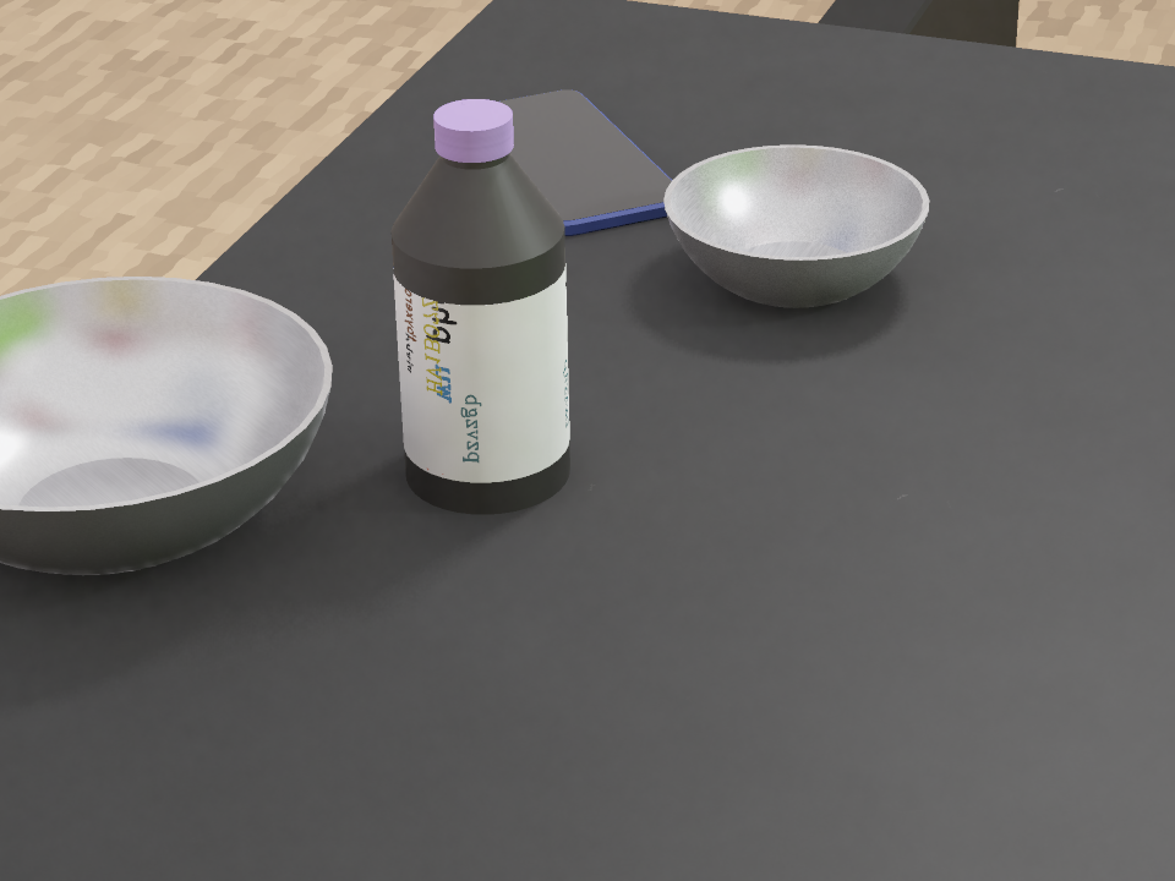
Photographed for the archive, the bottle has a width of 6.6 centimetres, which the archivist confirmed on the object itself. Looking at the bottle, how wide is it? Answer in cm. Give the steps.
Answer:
True span = 6.6 cm, as given
Answer: 6.6 cm
